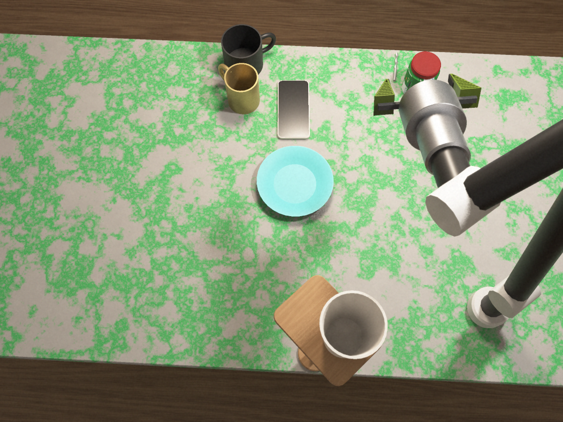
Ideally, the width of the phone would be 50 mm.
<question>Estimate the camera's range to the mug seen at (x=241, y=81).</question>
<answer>1232 mm</answer>
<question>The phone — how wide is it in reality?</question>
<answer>68 mm</answer>
